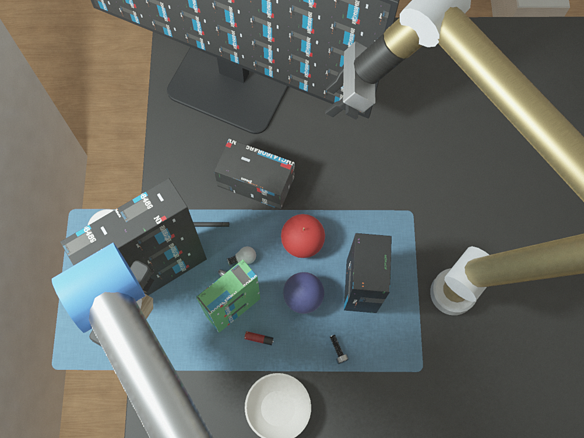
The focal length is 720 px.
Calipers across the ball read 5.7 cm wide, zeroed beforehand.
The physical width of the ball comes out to 5.7 cm.
